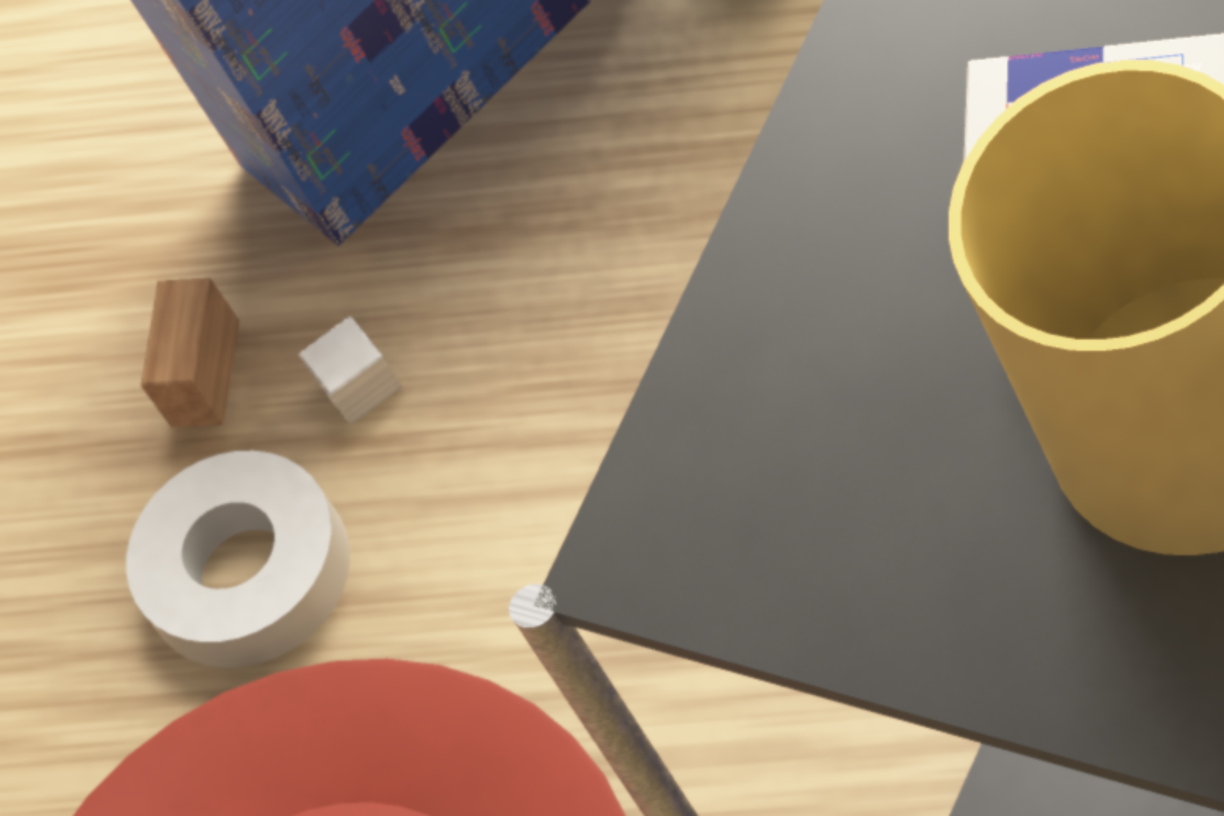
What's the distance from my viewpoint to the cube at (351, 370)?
~6.4 ft
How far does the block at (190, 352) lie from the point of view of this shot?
~6.4 ft
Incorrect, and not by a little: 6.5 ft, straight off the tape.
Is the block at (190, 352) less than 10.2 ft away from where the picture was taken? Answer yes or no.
yes
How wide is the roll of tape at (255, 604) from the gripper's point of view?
~0.2 ft
